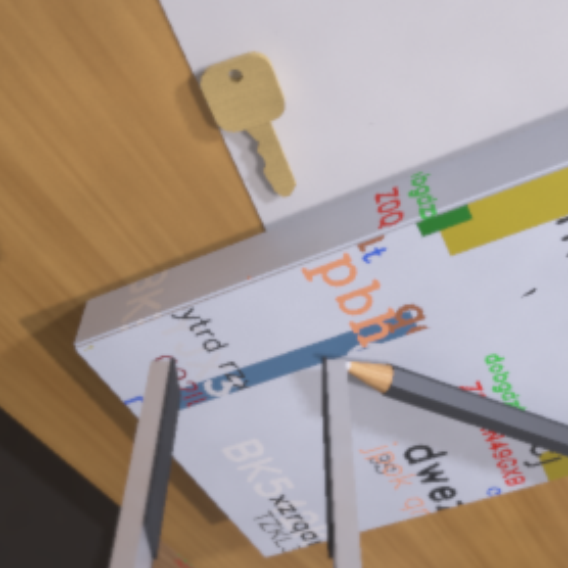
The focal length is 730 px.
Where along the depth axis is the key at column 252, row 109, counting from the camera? Approximately 20 cm.
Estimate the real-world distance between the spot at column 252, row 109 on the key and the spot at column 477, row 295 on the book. Just about 9 cm.
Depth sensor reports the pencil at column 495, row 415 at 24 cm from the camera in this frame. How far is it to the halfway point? Going by the figure you gave, it's 12 cm.
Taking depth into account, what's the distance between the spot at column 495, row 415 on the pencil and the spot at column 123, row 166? 14 cm
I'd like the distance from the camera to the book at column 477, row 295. That's 22 cm.
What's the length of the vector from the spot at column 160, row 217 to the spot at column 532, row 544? Straight line: 24 cm.
